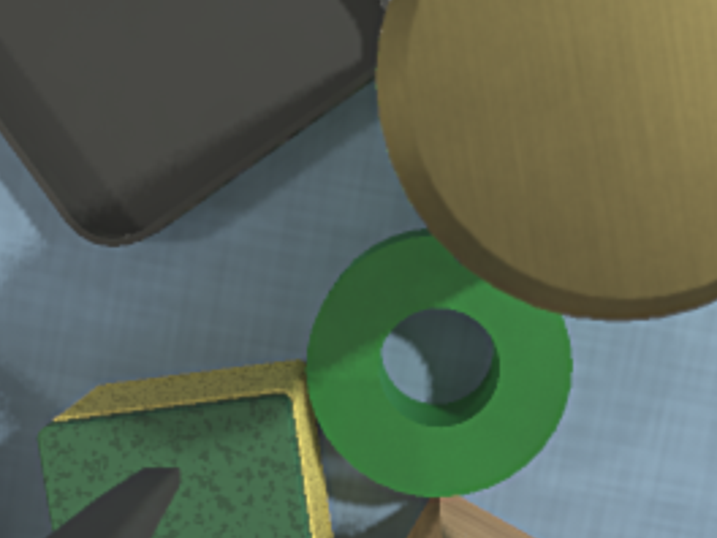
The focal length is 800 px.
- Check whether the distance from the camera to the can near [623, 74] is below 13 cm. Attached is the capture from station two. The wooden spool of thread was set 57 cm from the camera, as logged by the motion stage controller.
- yep
